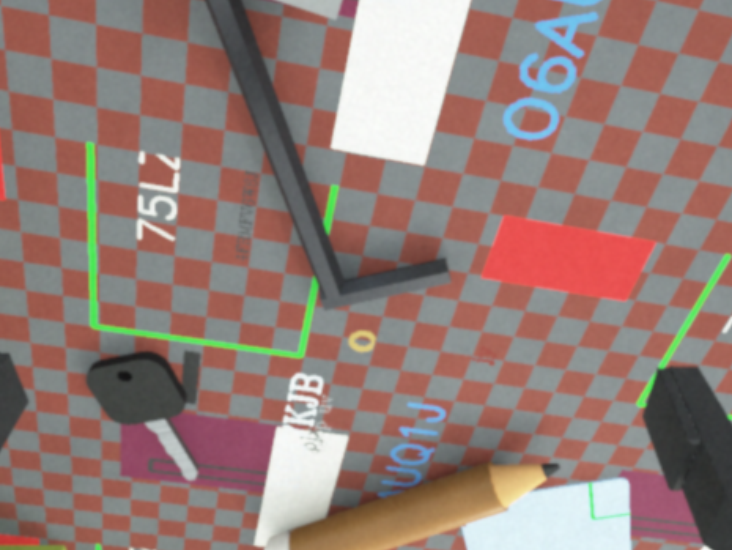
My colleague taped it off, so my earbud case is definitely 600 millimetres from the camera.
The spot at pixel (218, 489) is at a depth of 220 millimetres.
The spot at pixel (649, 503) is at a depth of 226 millimetres.
